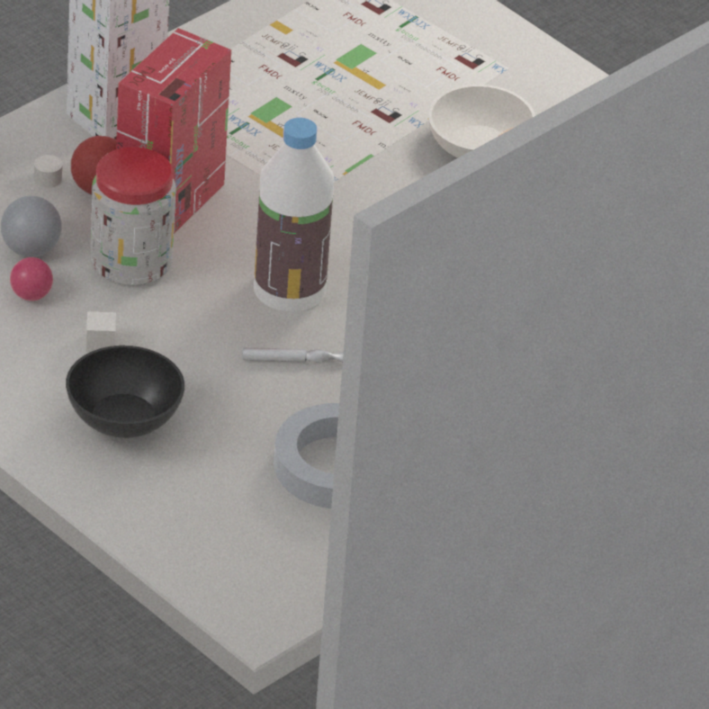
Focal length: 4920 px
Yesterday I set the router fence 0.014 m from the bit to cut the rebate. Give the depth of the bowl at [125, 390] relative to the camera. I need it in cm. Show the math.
True size ≈ 10.4 cm
Edge pixels: (67, 391), (183, 391)
Size in the image = 183 − 67 = 116 px
Depth = focal length × true size ÷ size in the image = 4920 × 10.4 ÷ 116 = 441.1 cm
